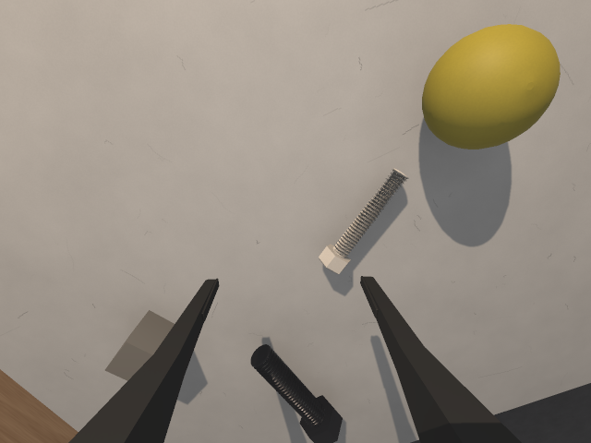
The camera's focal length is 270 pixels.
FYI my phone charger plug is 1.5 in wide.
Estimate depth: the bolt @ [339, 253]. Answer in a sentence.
The depth is 7.3 in.
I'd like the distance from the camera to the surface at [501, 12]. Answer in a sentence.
The surface at [501, 12] sits about 5.9 in away.
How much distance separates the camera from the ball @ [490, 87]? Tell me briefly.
4.5 in.
